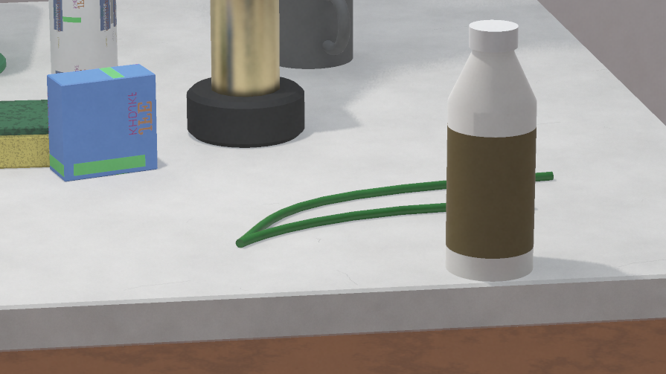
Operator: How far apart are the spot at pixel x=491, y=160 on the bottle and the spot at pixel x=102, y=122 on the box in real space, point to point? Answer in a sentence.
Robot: That's roughly 0.34 metres.
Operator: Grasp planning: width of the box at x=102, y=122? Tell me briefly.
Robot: Around 0.08 metres across.
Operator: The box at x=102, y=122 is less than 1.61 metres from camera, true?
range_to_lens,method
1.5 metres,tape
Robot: yes
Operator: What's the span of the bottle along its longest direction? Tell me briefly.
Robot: 0.15 metres end to end.
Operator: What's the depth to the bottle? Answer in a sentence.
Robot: That's 1.29 metres.
